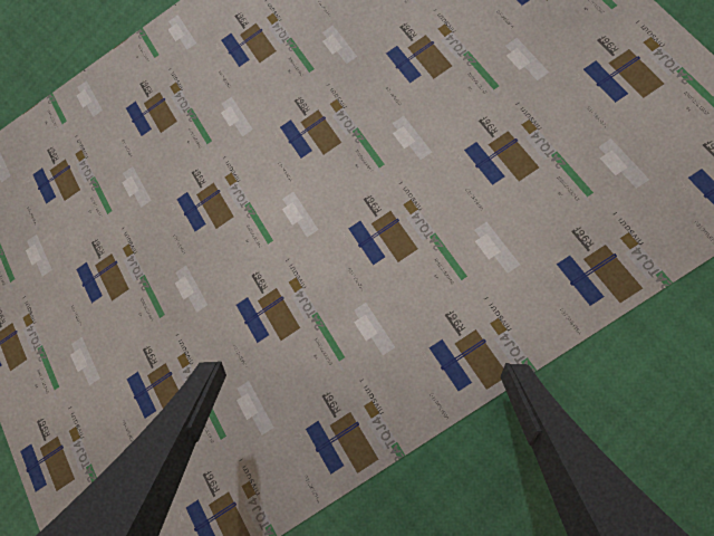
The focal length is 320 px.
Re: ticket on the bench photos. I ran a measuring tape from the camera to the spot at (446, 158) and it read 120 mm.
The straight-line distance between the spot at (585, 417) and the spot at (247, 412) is 116 mm.
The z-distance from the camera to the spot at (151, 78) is 143 mm.
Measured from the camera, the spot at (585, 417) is 102 mm away.
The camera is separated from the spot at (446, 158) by 120 mm.
